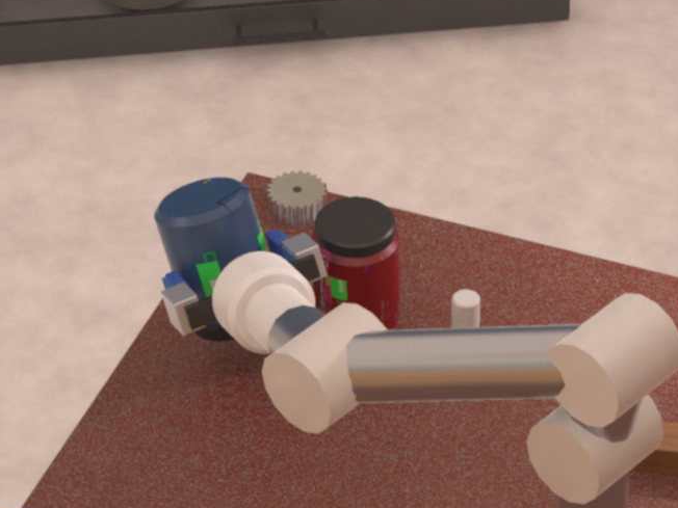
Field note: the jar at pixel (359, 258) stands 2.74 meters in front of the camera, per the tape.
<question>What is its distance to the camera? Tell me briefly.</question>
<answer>Based on your figure, 2.74 meters.</answer>
